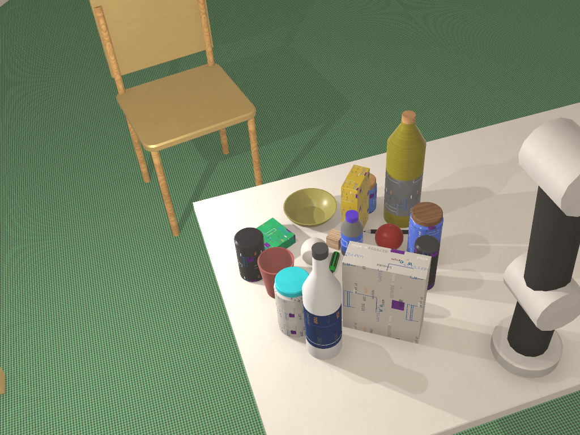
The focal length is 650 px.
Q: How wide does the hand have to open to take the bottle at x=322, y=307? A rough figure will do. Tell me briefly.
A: Just about 7 centimetres.
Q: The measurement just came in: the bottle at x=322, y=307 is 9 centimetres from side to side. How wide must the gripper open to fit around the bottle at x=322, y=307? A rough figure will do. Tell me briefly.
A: The stated value is 9 centimetres.
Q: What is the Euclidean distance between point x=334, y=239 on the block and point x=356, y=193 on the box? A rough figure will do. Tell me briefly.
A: It comes to 17 centimetres.
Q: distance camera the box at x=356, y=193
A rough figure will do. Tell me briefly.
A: 184 centimetres.
